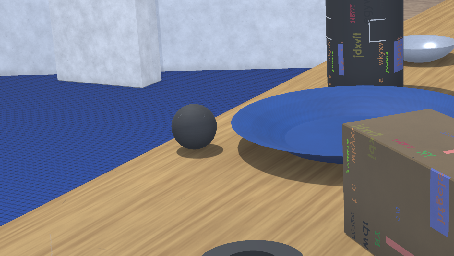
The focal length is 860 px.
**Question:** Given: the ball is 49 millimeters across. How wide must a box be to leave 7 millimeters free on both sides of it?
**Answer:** 63 millimeters

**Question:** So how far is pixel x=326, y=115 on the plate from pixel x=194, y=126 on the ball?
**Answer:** About 186 millimeters

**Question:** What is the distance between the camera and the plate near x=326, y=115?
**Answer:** About 1024 millimeters

